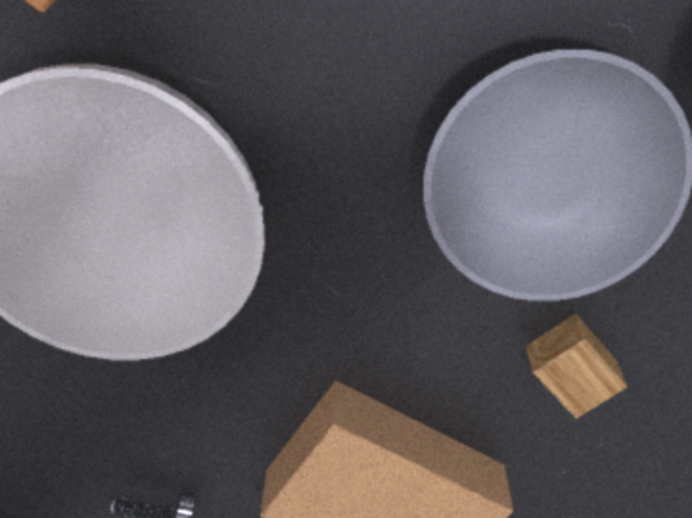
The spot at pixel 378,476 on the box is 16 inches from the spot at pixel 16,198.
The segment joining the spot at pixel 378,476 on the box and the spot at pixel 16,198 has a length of 16 inches.
